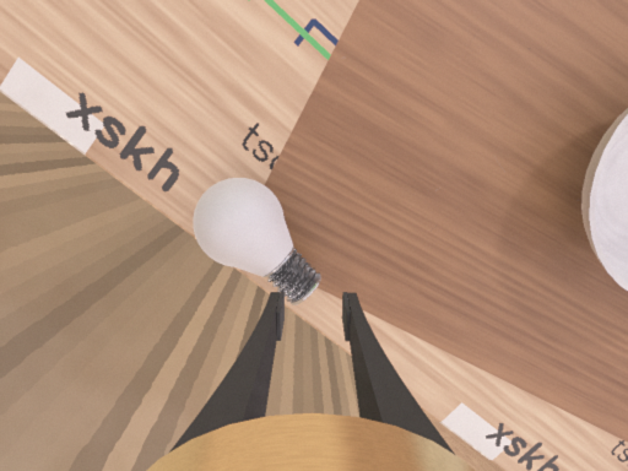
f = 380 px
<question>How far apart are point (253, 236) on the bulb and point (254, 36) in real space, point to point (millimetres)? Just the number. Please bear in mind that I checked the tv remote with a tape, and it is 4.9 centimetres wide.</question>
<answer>116</answer>
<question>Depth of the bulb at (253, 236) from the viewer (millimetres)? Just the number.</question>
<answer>196</answer>
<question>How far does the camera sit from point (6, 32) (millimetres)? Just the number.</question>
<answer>212</answer>
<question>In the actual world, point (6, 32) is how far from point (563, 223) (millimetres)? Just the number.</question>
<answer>355</answer>
